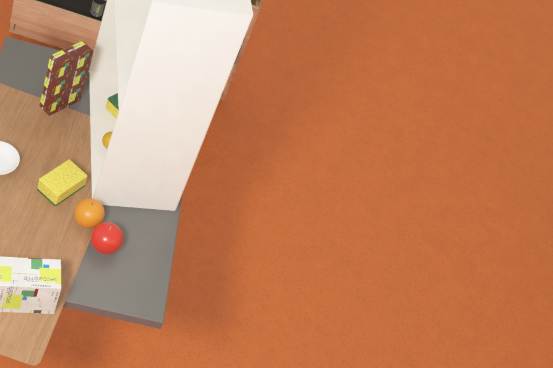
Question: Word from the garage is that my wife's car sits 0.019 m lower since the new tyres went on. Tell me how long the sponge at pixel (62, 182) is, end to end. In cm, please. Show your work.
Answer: Distance from the camera ≈ 229.4 cm
Endpoints: (43, 195), (80, 169)
Span in the image = √((80 − 43)² + (195 − 169)²) = 45 px
Focal length ≈ 1040 px
Real span = distance from the camera × span in the image ÷ focal length = 229.4 × 45 ÷ 1040 = 9.9 cm
